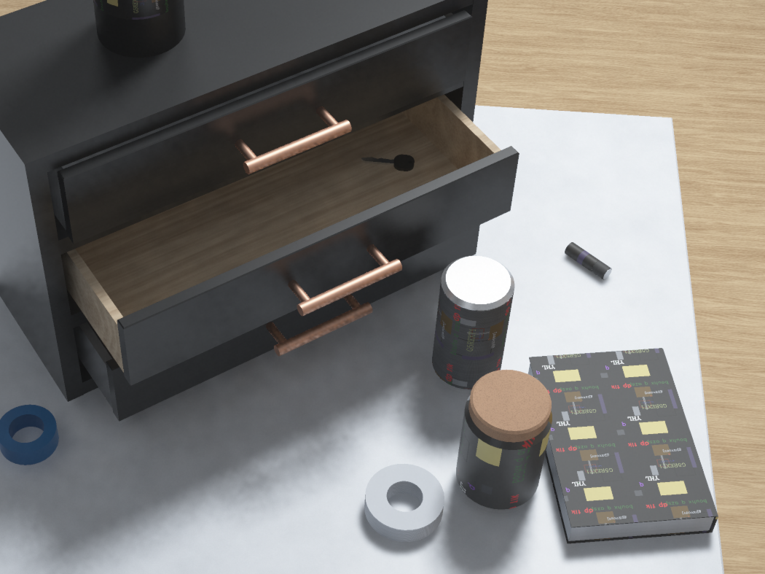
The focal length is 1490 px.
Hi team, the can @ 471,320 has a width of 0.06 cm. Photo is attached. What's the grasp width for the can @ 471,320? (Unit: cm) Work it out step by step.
0.06 cm can't be right, so I'll go by the picture.
Distance from the camera ~ 134.7 cm
Edge pixels: (436, 318), (507, 327)
Apparent size = sqrt((507 - 436)**2 + (327 - 318)**2) = 72 px
True size = distance from the camera * apparent size / focal length = 134.7 * 72 / 1490 = 6.5 cm
